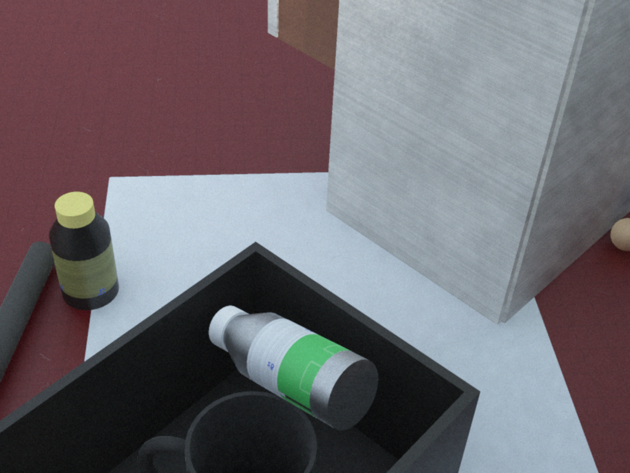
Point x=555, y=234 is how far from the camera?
73.9 centimetres

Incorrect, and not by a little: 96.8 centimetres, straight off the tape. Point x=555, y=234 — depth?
96.8 centimetres

